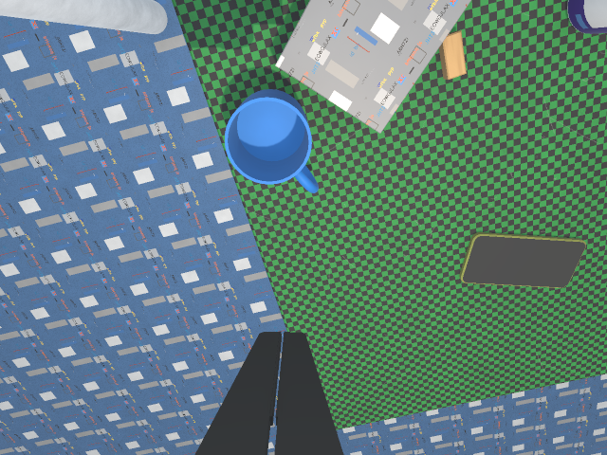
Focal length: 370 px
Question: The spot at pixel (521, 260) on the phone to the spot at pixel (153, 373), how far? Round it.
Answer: 167 cm

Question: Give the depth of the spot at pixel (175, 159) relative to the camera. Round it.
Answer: 129 cm

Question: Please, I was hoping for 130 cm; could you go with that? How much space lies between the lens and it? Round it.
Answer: 129 cm

